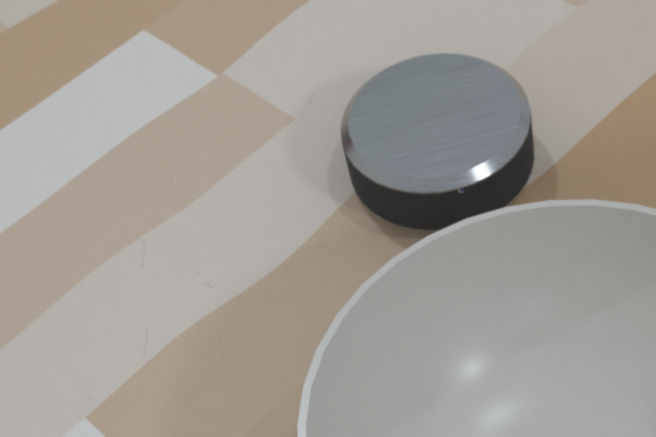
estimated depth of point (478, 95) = 65 cm
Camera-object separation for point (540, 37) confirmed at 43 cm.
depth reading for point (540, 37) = 43 cm
